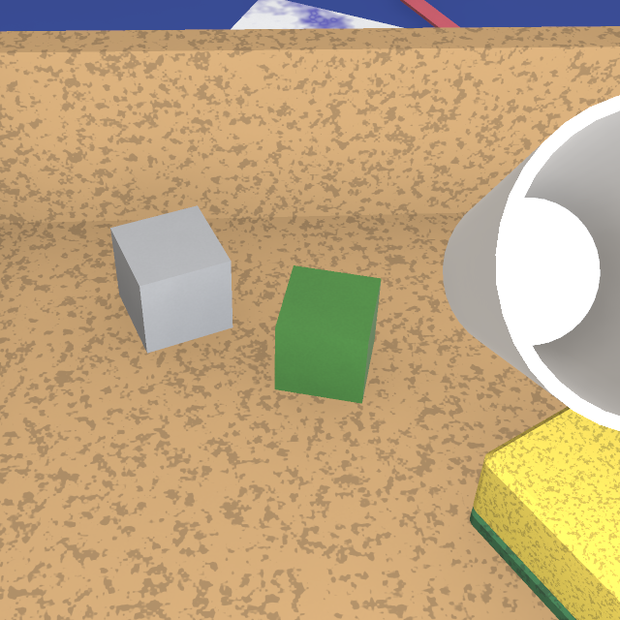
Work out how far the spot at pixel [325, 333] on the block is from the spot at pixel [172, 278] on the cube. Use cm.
5.3
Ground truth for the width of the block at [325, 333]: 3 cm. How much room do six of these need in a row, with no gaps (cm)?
18
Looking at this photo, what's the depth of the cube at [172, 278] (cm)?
32.7
